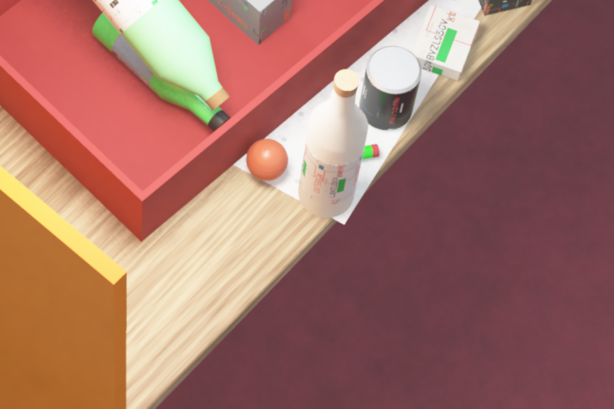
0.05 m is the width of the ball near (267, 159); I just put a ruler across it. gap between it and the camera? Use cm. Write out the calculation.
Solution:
Actual span = 5.0 cm (as stated)
Edges: (252, 145), (282, 174)
Span in pixels = sqrt((282 - 252)^2 + (174 - 145)^2) = 42 px
Focal length: about 2100 px
Depth = focal length * actual span / span in pixels = 2100 * 5.0 / 42 = 250.0 cm
